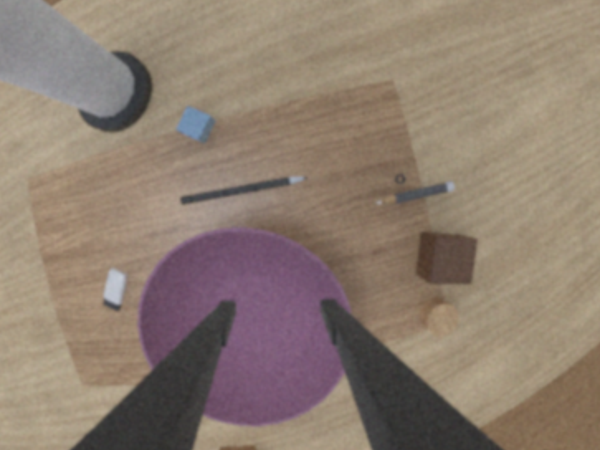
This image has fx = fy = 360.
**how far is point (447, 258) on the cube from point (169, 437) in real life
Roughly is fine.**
30 cm

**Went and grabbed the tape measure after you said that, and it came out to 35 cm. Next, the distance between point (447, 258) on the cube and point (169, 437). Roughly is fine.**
35 cm

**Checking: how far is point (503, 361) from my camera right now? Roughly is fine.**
43 cm

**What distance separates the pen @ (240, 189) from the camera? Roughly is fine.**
40 cm

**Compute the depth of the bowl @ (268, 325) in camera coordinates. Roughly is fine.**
42 cm

